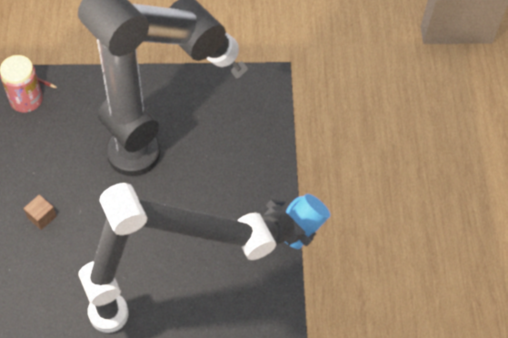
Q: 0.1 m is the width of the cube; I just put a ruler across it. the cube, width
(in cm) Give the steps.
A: Physical size = 10.0 cm, as given
There's nothing to calculate: the width is 10.0 cm.
